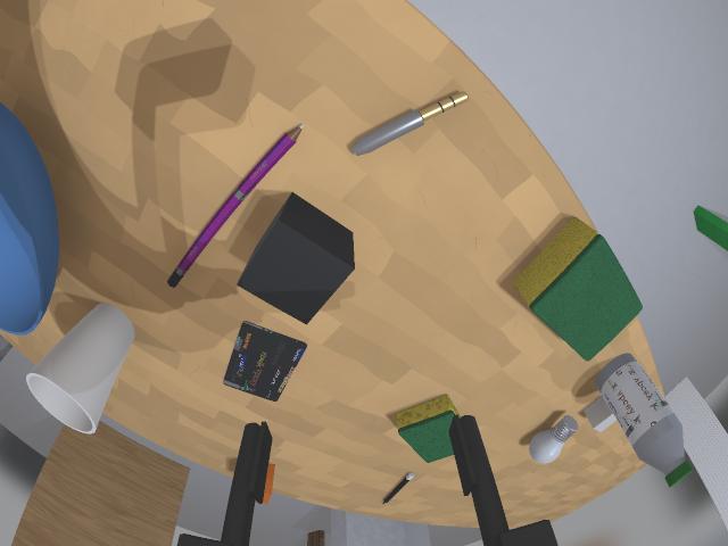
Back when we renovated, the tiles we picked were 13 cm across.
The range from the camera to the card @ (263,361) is 26 cm.
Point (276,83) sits 16 cm from the camera.
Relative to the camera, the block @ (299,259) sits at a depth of 16 cm.
